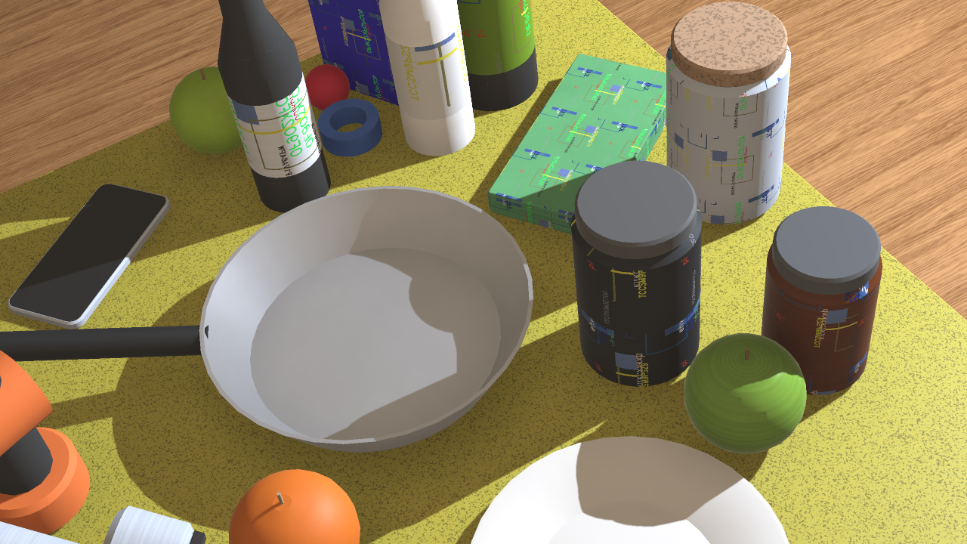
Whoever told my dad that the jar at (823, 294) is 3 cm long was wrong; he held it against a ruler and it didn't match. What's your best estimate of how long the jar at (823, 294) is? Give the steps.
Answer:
Distance ≈ 88.5 cm
Edge pixels: (805, 380), (834, 207)
Size in the image = √((834 - 805)² + (380 - 207)²) = 175 px
Focal length ≈ 1350 px
True size = distance · size in the image / focal length = 88.5 · 175 / 1350 = 11.5 cm
